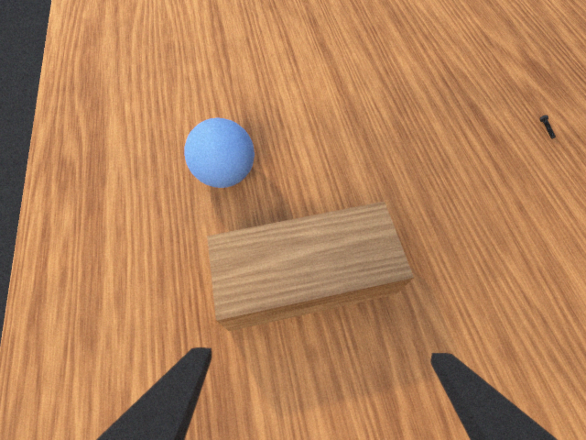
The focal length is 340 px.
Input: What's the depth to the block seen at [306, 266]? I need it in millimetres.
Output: Looks like 167 millimeters.
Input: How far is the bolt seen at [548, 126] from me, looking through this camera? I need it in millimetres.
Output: Close to 242 millimeters.
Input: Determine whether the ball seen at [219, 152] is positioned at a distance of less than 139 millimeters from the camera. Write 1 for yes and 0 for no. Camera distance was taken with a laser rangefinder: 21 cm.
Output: 0
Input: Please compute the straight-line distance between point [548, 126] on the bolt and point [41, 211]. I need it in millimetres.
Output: Straight line: 386 millimeters.
